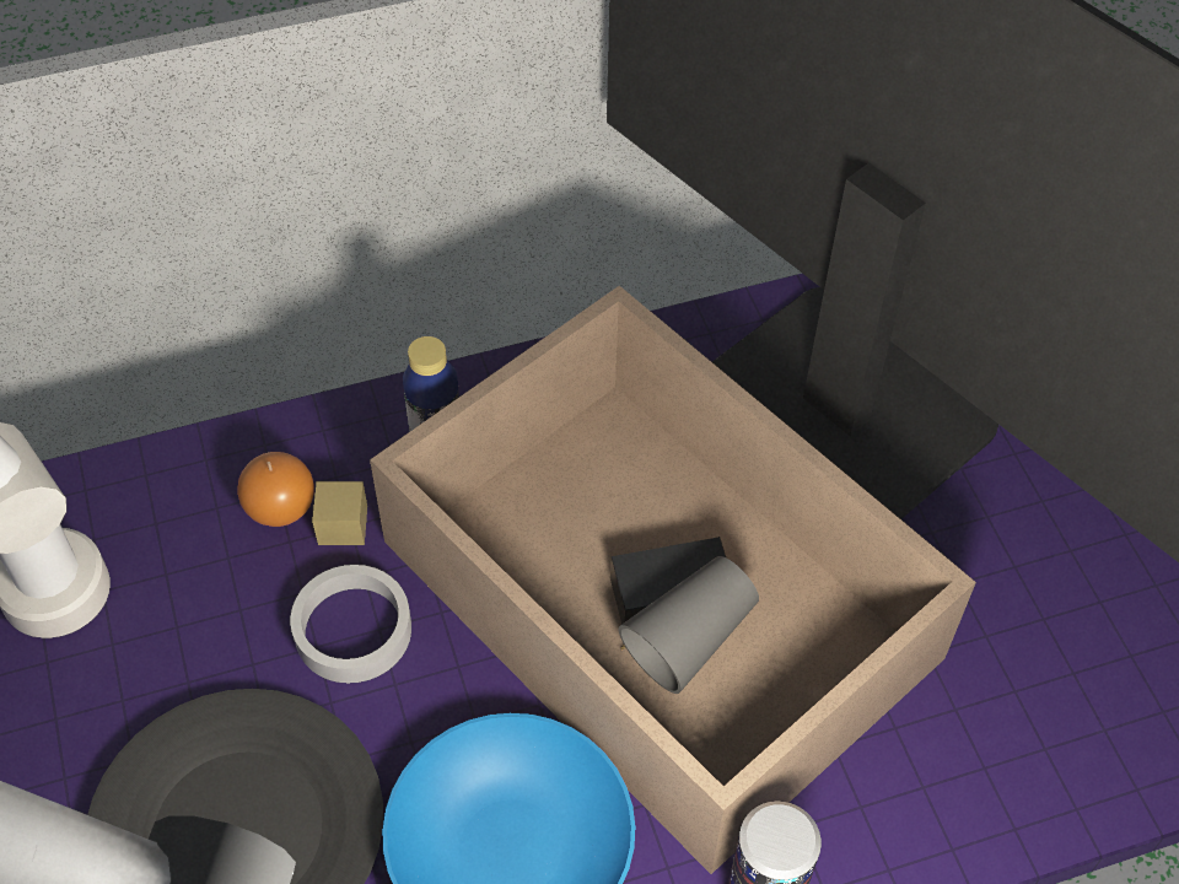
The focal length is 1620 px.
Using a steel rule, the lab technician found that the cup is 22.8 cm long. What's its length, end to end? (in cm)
It's 22.8 cm long.
